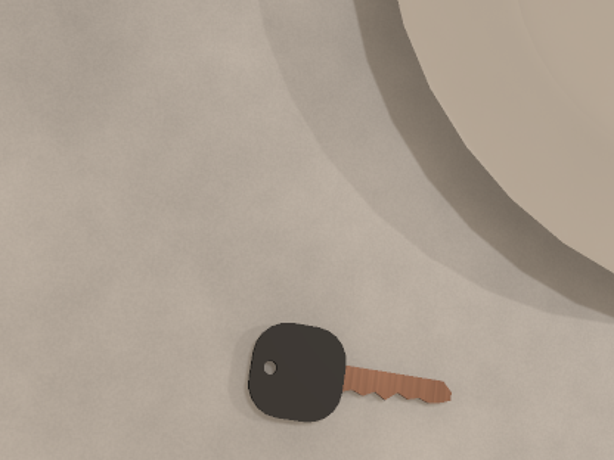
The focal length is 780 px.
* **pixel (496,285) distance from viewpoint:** 24.6cm.
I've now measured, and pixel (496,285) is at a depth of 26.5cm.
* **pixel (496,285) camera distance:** 26.5cm.
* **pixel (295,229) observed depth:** 25.4cm.
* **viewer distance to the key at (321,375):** 24.3cm.
